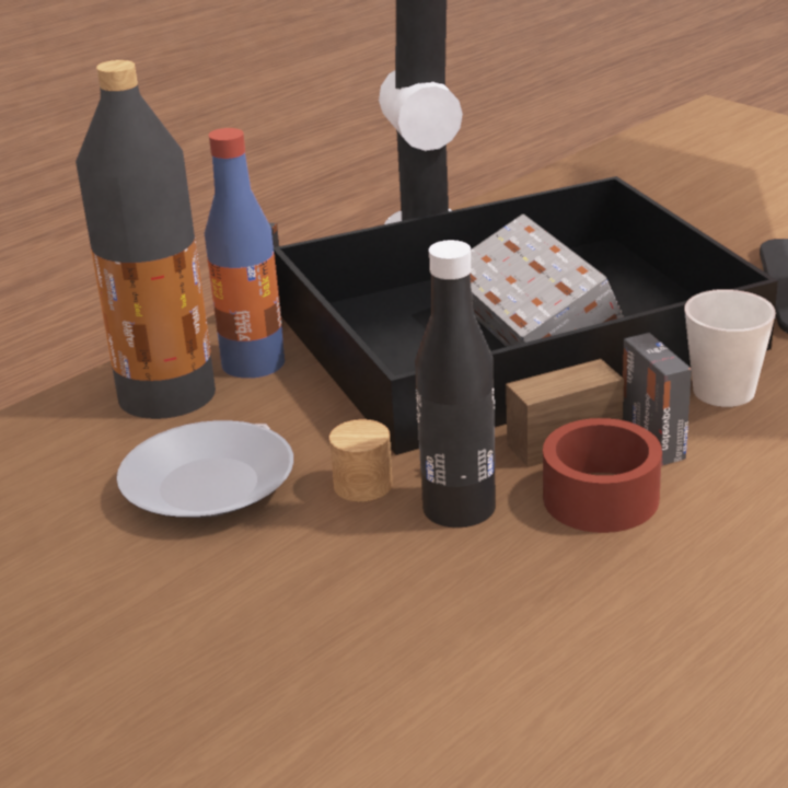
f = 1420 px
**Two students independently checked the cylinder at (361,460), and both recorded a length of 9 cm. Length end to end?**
9 cm

